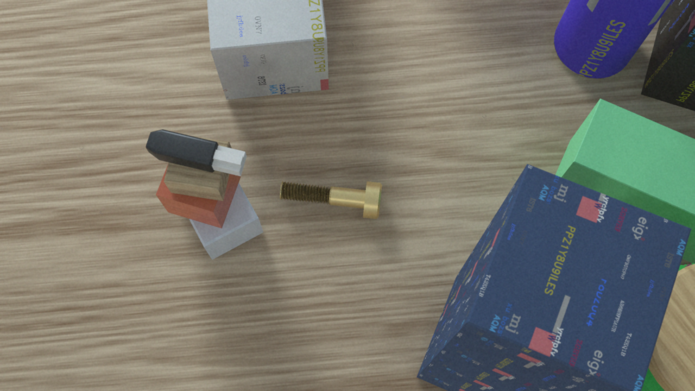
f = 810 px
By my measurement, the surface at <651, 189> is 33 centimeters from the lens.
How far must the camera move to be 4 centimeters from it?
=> 29 centimeters
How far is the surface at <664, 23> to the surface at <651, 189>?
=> 10.8 centimeters
